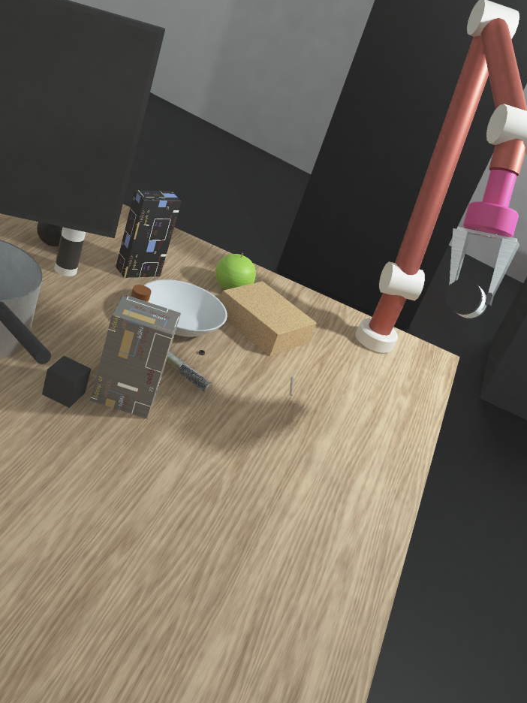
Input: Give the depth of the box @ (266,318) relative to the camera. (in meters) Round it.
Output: approx. 1.6 m
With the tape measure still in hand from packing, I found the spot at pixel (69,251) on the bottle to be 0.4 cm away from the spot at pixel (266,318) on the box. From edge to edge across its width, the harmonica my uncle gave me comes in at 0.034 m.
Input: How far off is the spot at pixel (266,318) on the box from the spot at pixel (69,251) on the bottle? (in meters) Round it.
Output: It looks closer to 0.4 m, so I'd double-check that 0.4 cm.
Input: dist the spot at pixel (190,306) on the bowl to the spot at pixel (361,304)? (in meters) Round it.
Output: approx. 1.9 m
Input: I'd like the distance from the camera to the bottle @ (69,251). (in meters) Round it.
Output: approx. 1.6 m
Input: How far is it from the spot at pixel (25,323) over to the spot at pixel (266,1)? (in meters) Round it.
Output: approx. 3.4 m
